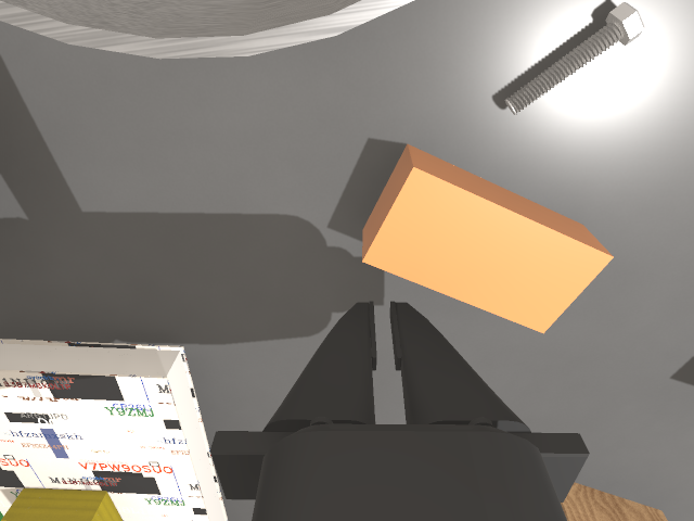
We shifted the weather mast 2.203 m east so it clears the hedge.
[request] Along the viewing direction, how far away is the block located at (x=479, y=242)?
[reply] 0.134 m
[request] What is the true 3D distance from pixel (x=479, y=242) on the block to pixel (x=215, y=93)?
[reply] 0.097 m
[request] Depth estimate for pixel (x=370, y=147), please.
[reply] 0.143 m
